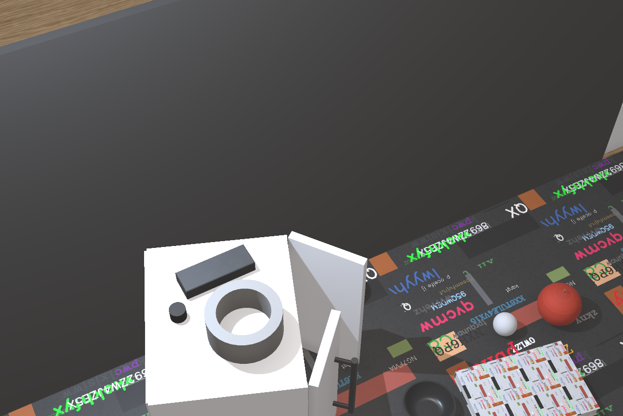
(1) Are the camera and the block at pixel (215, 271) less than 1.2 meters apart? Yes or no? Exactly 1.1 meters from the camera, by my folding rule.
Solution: yes
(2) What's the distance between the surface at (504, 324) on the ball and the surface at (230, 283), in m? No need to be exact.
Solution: ~0.5 meters
